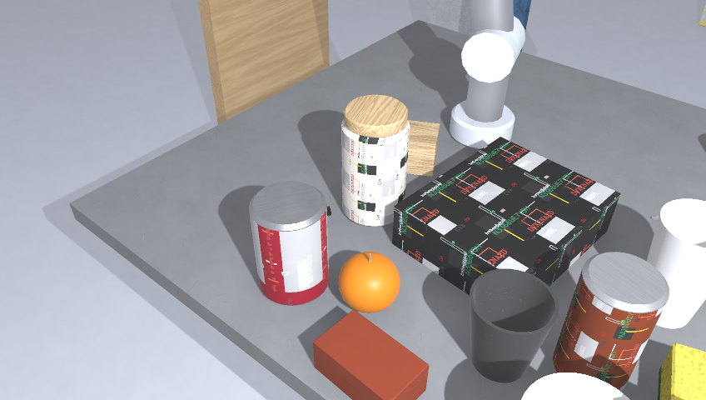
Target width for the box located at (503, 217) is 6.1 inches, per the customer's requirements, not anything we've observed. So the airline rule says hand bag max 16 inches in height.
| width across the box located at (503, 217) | 7.3 inches |
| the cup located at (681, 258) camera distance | 21 inches |
